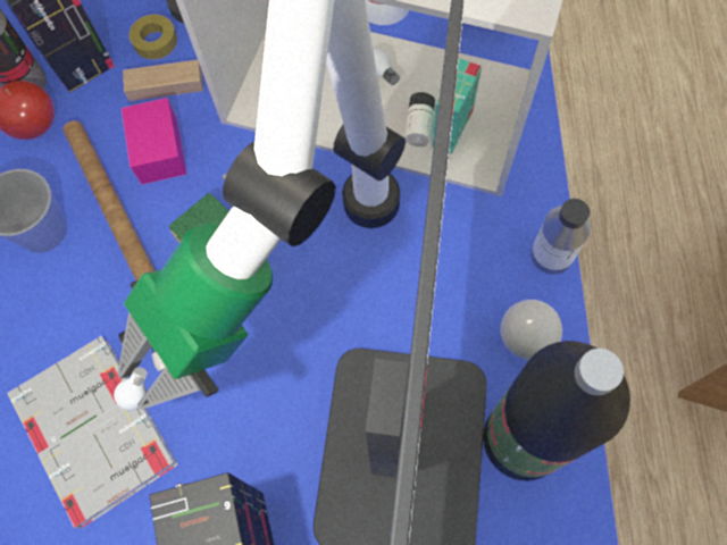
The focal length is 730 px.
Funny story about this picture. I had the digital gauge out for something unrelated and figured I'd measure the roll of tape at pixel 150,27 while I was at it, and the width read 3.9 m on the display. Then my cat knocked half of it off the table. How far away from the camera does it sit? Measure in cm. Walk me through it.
3.9 m can't be right, so I'll go by the picture.
Actual span: about 6.0 cm
Edges: (133, 46), (172, 27)
Span in pixels = sqrt((172 - 133)^2 + (46 - 27)^2) = 43 px
Distance from the camera = focal length * actual span / span in pixels = 730 * 6.0 / 43 = 101.9 cm
